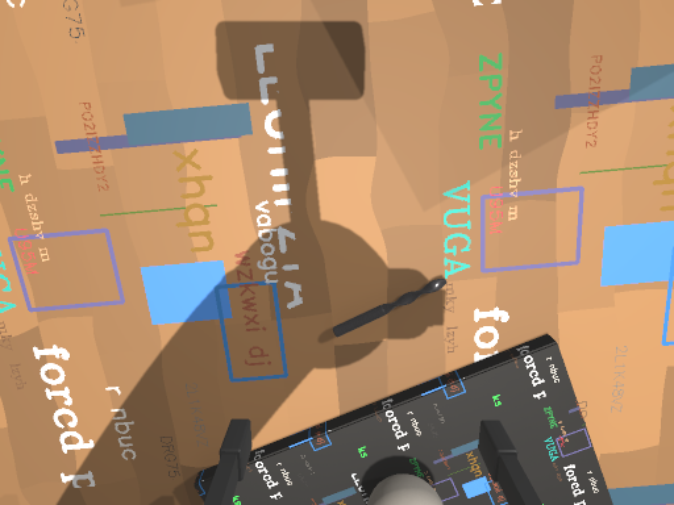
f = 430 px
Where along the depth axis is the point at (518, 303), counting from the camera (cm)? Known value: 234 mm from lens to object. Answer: 23.4 centimetres
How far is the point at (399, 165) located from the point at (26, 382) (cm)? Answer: 23.7 centimetres
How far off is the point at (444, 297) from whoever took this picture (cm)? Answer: 23.3 centimetres
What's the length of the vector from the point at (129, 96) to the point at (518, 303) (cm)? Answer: 22.3 centimetres
